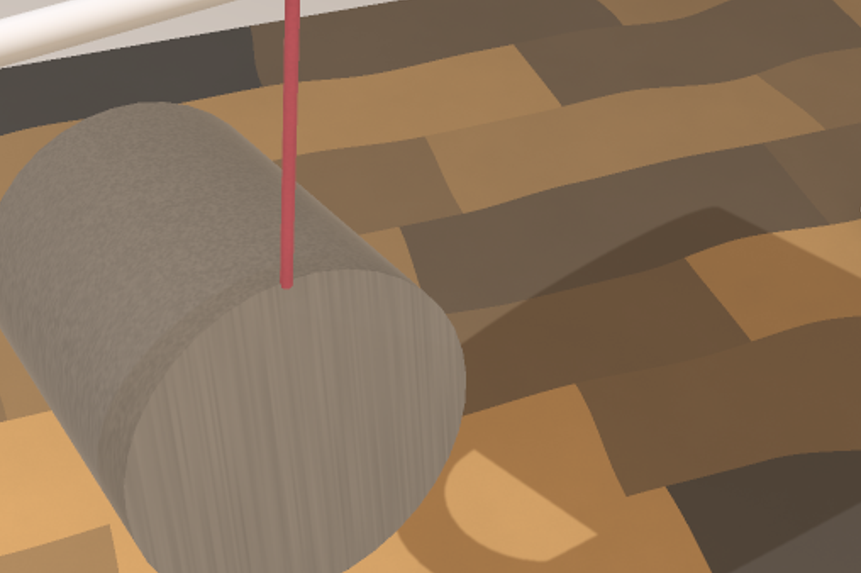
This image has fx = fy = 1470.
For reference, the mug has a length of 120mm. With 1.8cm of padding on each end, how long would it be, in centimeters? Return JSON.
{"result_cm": 15.6}
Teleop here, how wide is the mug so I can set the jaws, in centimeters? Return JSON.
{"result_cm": 7.5}
